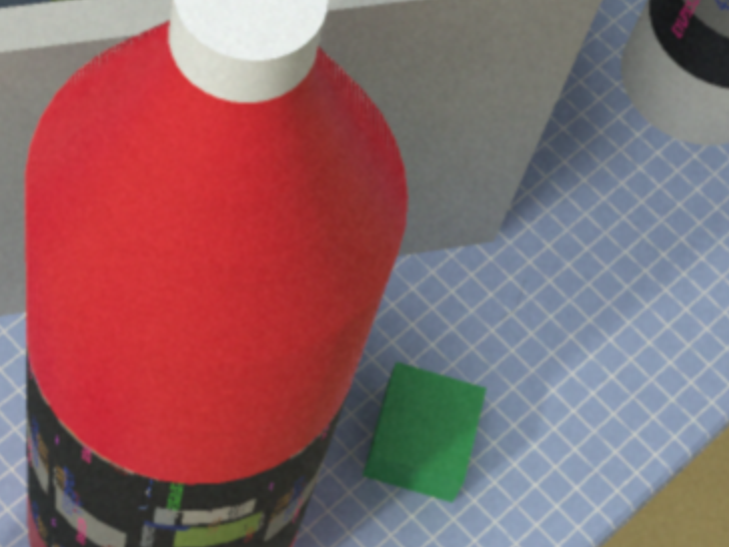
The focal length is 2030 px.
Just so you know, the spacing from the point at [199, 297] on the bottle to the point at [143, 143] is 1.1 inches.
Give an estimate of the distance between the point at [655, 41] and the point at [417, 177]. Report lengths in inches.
3.6 inches
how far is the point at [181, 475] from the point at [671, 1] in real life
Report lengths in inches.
8.9 inches
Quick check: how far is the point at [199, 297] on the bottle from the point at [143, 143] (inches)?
1.1 inches
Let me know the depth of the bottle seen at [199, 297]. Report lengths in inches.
13 inches
